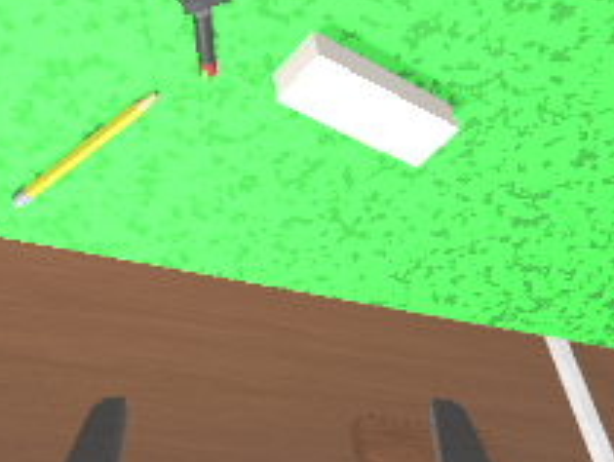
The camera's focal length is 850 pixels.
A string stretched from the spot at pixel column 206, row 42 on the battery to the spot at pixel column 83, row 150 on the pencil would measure 113mm.
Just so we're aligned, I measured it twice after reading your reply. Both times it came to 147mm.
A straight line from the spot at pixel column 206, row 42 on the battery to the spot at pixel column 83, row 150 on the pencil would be 147mm long.
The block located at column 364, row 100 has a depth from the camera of 653mm.
